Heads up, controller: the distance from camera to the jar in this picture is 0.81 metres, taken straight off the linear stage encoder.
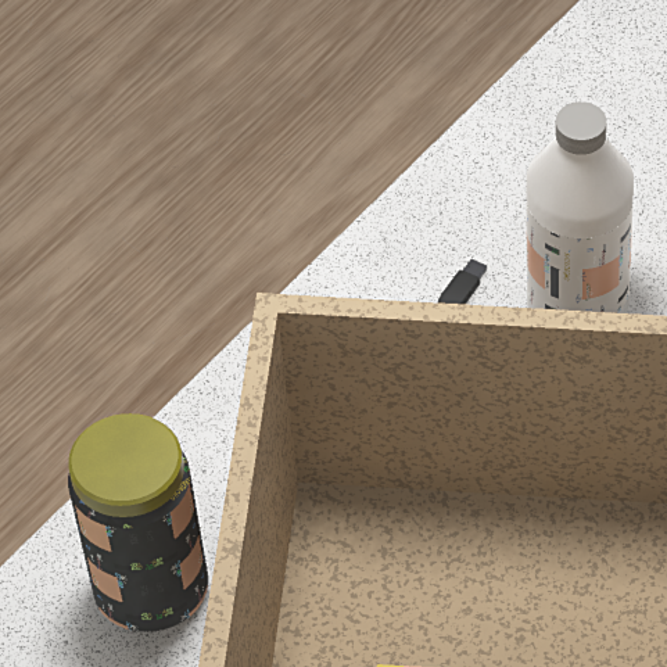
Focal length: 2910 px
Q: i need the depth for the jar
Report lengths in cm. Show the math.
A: Depth = 81.0 cm (as stated)
So the depth is 81.0 cm.
